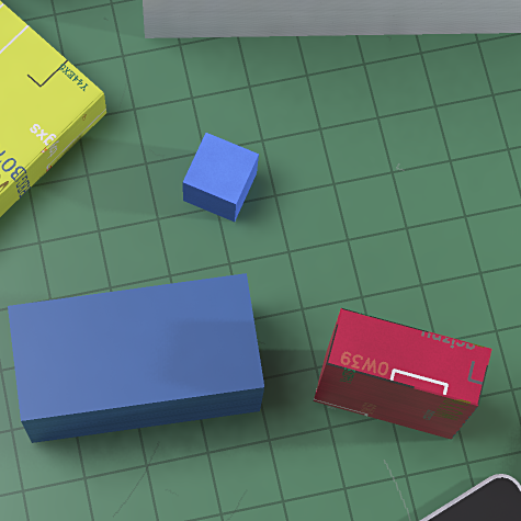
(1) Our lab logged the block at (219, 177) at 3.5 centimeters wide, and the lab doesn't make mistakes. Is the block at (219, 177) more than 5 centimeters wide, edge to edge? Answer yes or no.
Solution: no
